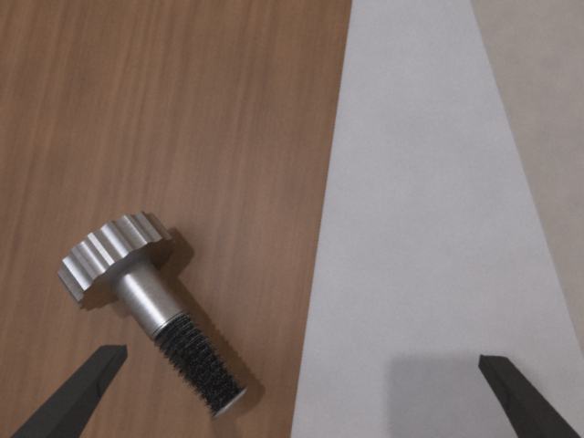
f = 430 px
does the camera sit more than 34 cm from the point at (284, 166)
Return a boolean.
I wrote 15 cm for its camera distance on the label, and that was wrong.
false

